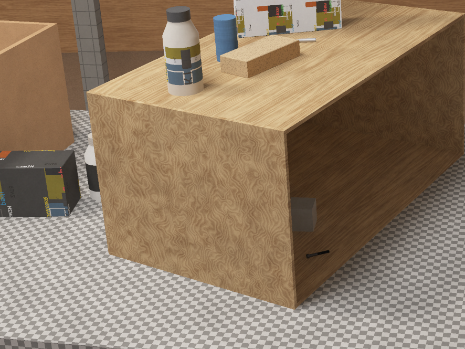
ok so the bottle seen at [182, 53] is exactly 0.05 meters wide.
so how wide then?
0.05 meters
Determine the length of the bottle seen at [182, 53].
0.13 meters
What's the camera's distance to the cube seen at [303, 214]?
1.59 meters
